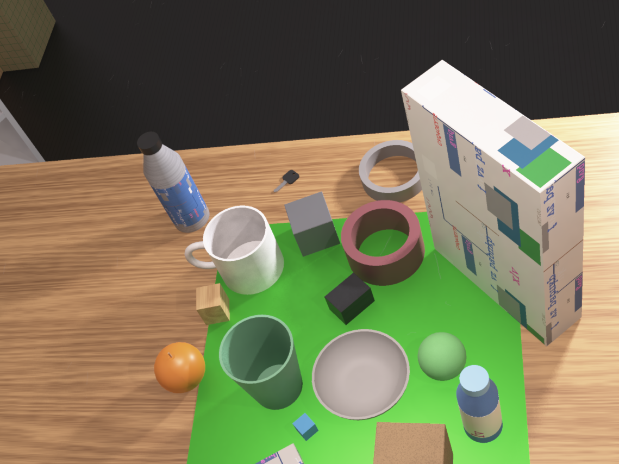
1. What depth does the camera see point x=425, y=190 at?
106.1 cm
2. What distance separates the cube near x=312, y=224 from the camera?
117.2 cm
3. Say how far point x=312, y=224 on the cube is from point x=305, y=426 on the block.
27.1 cm
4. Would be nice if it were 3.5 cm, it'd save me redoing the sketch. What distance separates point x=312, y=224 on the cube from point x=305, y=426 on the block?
27.1 cm
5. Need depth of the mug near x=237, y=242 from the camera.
123.6 cm
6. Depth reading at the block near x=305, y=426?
104.5 cm
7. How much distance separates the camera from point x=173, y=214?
125.3 cm
